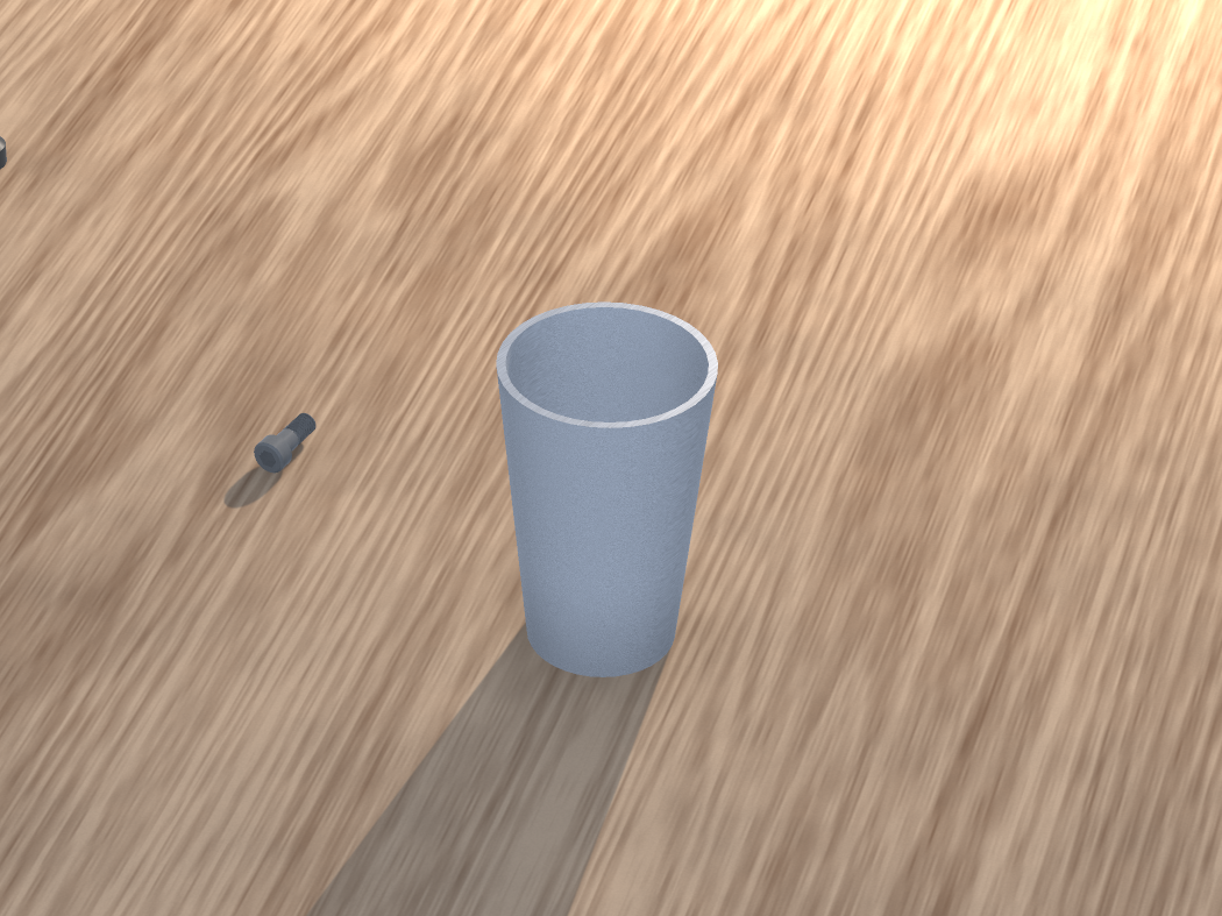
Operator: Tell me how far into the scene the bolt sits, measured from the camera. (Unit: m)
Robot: 1.48 metres
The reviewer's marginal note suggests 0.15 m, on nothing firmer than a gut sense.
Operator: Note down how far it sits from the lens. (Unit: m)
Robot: 1.48 metres
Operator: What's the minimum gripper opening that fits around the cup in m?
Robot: 0.06 metres
